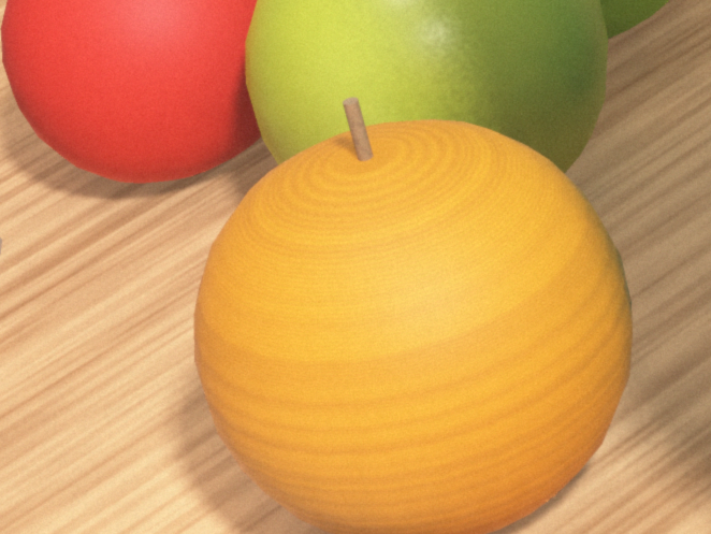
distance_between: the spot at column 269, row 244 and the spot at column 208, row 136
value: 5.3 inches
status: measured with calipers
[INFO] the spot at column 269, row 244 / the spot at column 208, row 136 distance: 5.3 inches
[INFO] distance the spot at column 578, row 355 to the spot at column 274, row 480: 1.9 inches
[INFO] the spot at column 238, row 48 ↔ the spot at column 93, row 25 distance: 1.1 inches
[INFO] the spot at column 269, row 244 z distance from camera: 17.3 inches
